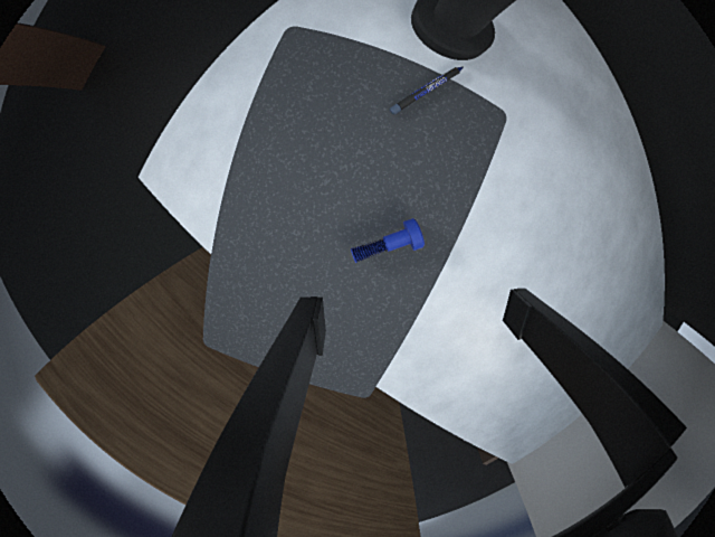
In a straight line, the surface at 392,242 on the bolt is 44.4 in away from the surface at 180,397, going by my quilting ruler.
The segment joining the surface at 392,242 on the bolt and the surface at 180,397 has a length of 44.4 in.
